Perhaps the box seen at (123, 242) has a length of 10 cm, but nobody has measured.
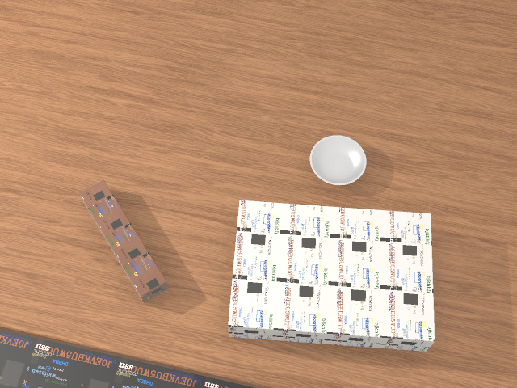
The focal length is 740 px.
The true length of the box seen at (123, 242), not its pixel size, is 21 cm.
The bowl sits 125 cm from the camera.
